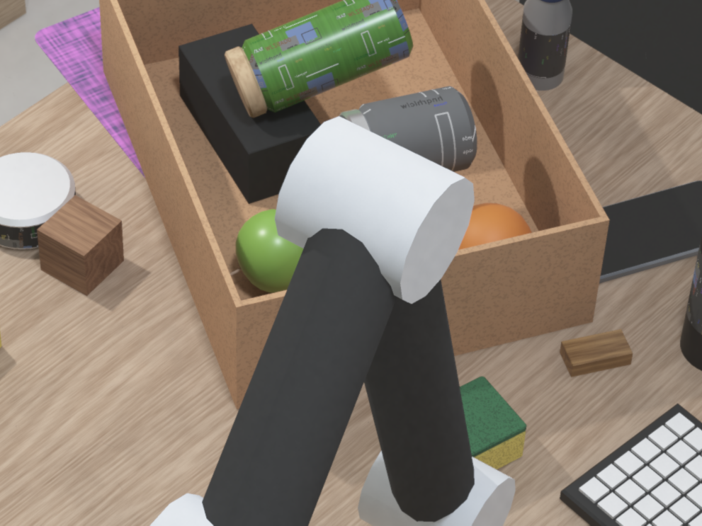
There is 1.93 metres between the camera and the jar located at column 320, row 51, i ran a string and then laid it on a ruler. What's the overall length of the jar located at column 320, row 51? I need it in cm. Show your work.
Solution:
Depth = 193.0 cm (given)
Edges: (235, 86), (404, 17)
Apparent span = √((404 - 235)² + (86 - 17)²) = 183 px
Focal length ≈ 2370 px
Real span = depth × apparent span / focal length = 193.0 × 183 / 2370 = 14.9 cm
